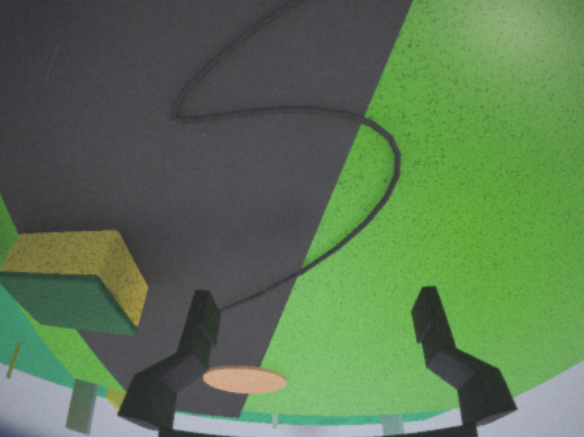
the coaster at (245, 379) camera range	33.2 cm
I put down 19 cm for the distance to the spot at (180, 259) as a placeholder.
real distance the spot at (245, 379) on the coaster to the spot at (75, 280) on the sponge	25.8 cm
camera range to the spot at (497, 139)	12.8 cm
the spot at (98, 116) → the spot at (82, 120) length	1 cm
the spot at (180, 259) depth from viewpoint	18.7 cm
